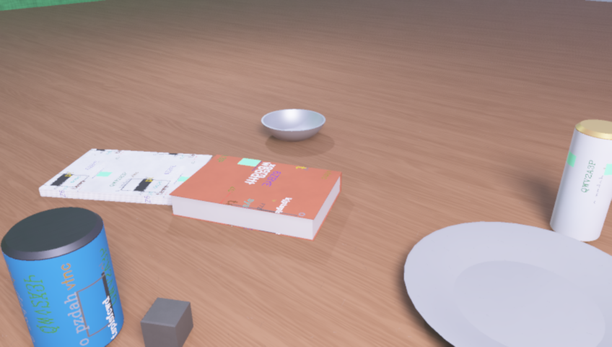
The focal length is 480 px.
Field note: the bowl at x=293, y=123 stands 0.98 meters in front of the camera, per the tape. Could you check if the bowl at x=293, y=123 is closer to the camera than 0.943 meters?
No.
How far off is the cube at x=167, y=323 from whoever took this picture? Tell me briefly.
The camera is 0.441 meters from the cube at x=167, y=323.
